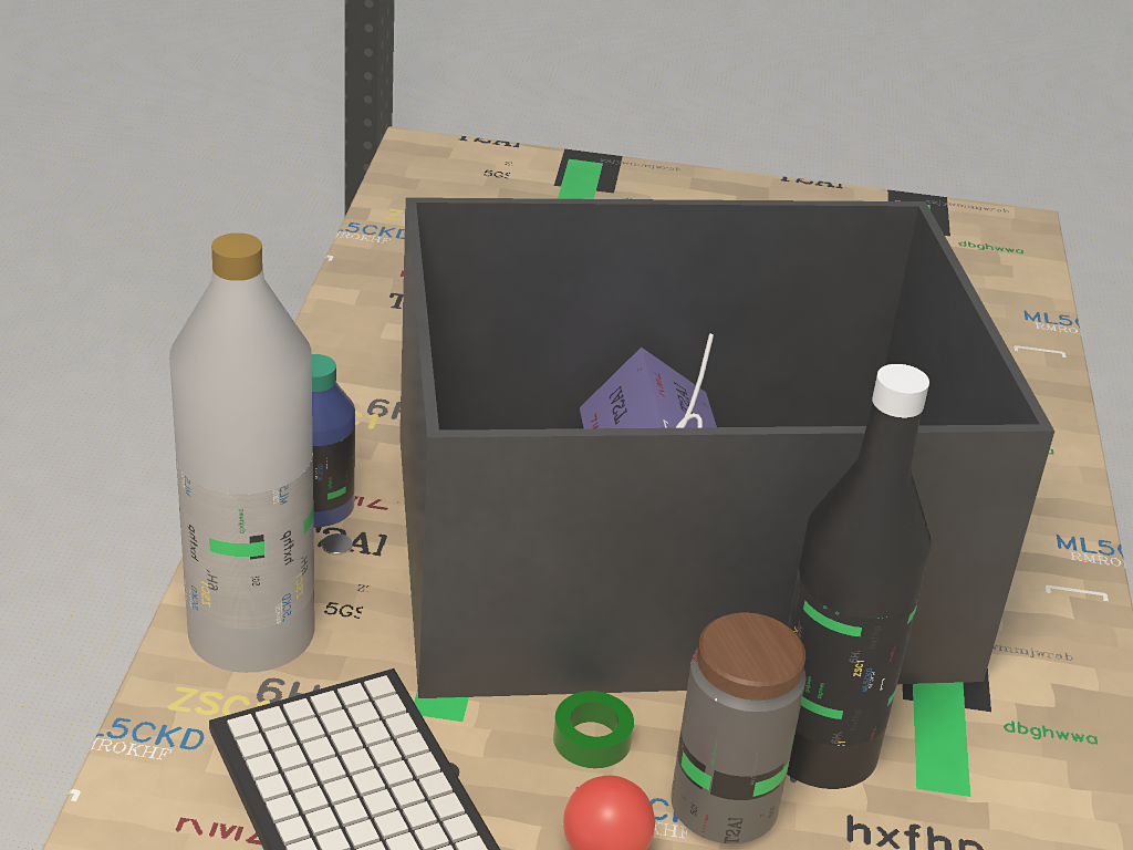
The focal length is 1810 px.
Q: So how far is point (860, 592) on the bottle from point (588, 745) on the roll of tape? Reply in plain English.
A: I get 21.4 cm.
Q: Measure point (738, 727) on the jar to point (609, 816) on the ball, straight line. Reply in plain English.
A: It comes to 9.5 cm.
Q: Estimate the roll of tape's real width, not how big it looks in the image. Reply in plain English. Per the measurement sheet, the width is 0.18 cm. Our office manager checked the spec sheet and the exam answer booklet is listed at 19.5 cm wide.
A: Roughly 5.1 cm. The 0.18 cm figure must have the wrong number or unit.
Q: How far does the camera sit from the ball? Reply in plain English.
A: Its depth is about 108.5 cm.
